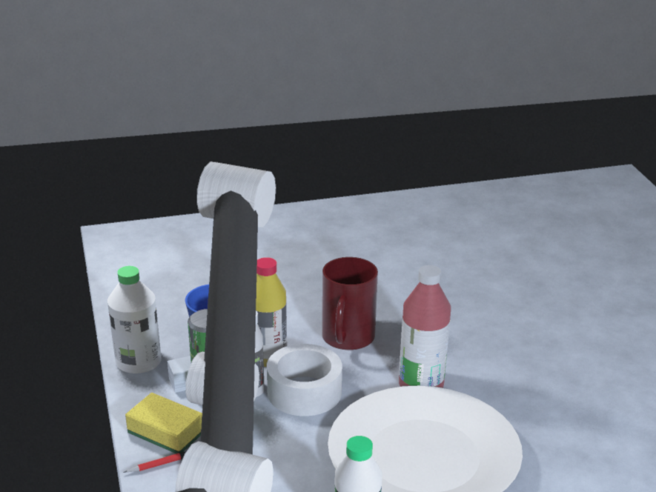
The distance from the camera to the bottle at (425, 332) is 1.47 meters.
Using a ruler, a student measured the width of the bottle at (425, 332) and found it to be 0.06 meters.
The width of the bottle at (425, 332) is 0.06 meters.
